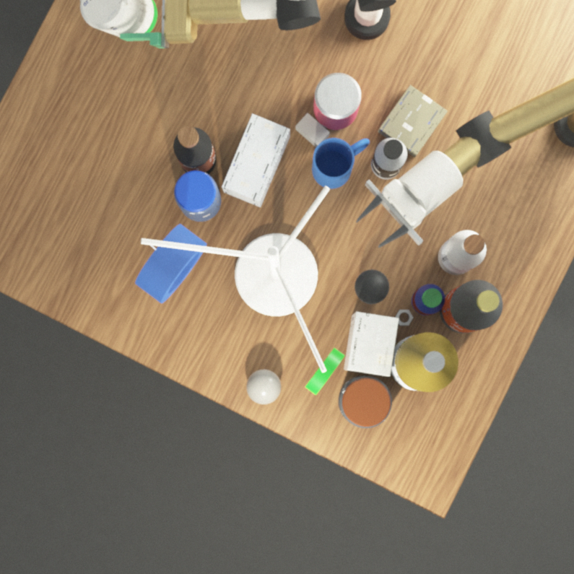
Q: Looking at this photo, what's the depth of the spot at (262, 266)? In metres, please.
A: 2.25
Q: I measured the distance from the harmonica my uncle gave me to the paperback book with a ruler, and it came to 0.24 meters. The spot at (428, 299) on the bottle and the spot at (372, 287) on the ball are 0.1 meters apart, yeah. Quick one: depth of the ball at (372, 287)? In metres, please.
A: 2.18
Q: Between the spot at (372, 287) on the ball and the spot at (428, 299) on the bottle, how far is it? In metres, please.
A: 0.1
